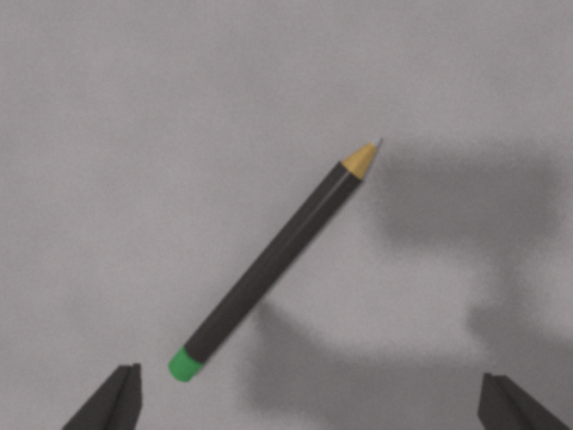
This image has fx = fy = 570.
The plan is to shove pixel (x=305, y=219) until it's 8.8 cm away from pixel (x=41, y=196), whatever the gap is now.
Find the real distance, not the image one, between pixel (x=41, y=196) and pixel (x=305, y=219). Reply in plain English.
The distance is about 8 cm.
